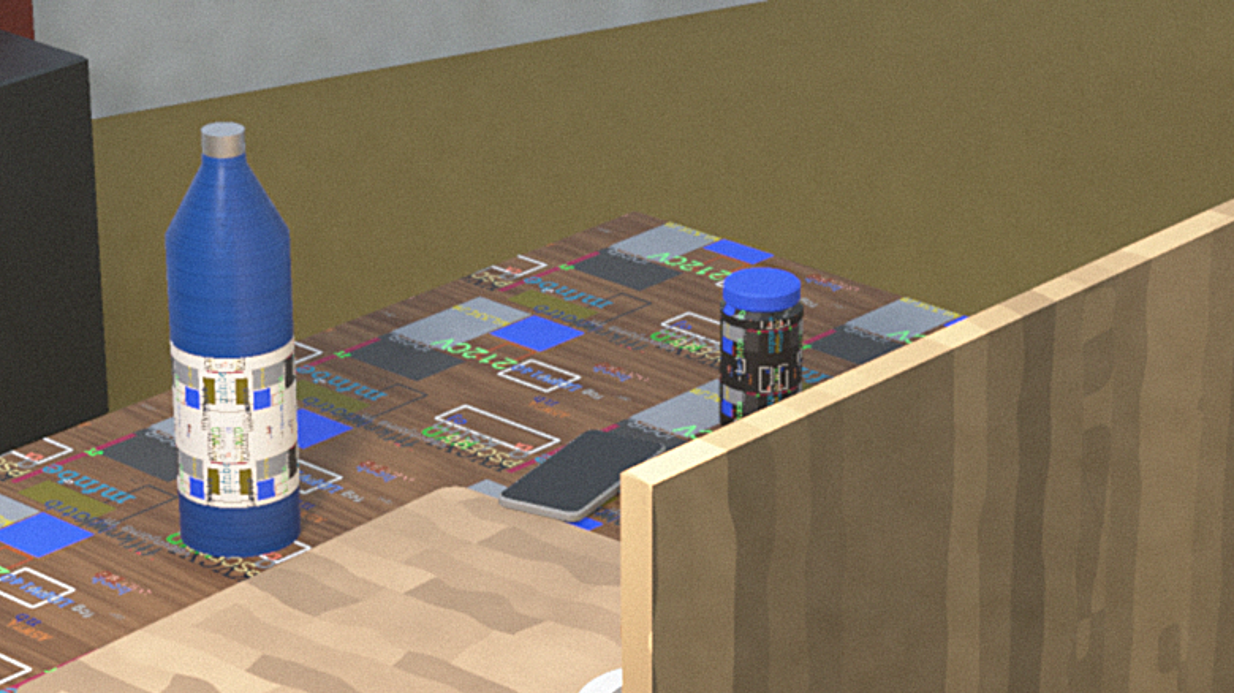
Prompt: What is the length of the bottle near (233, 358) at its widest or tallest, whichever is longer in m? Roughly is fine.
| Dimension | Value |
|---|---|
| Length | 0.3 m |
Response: 0.3 m

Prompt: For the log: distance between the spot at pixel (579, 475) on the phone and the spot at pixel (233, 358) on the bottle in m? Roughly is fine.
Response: 0.3 m

